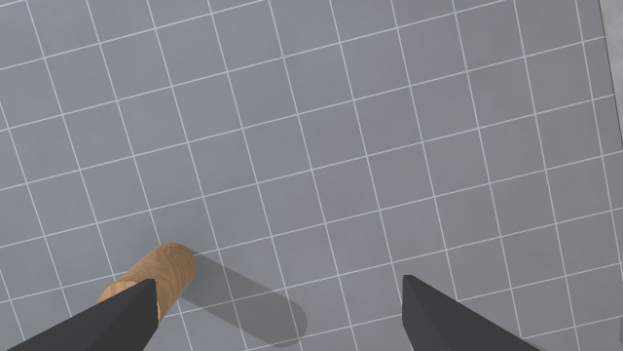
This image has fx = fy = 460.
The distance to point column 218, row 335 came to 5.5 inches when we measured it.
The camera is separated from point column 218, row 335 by 5.5 inches.
